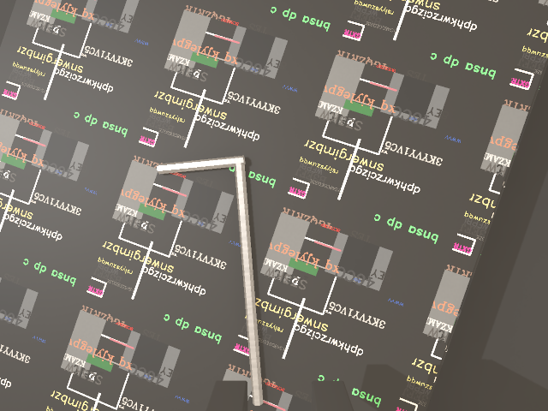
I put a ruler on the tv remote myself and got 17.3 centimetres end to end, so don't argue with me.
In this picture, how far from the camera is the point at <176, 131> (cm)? Close to 14 centimetres.
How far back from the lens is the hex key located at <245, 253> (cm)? I'd say 13.3 centimetres.
